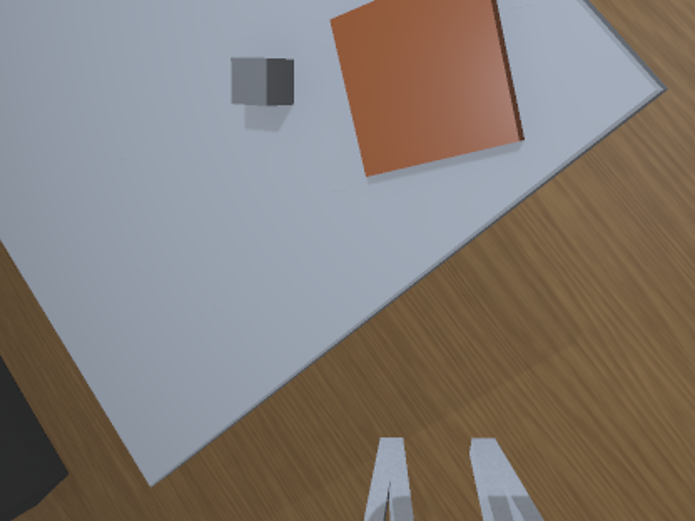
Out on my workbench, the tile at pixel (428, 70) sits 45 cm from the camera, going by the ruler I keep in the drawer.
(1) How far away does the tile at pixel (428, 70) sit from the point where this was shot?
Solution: 45 cm
